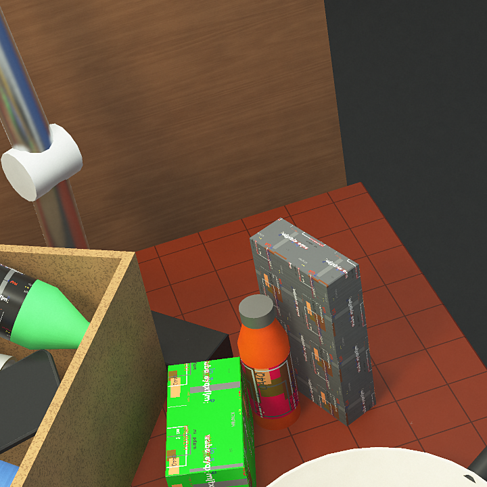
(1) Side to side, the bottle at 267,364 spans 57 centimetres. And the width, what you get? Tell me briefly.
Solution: It looks closer to 4.4 centimetres, so I'd double-check that 57 centimetres.
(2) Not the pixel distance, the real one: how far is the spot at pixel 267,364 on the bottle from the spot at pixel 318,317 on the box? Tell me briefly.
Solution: The distance is about 6.5 centimetres.
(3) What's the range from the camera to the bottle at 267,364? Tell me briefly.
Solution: 110.1 centimetres, roughly.
